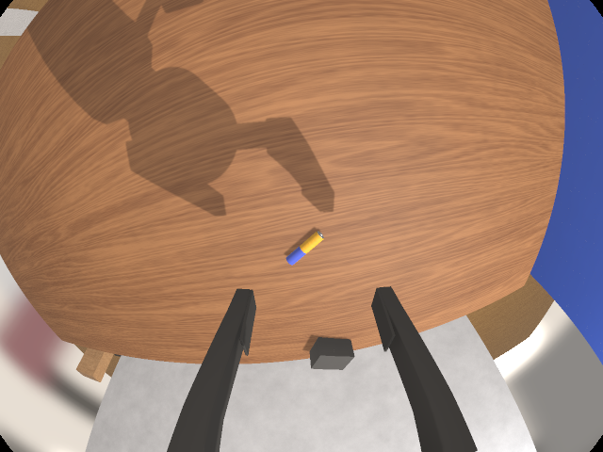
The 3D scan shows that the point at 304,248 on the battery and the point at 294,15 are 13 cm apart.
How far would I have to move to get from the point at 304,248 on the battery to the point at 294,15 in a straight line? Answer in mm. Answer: 130mm
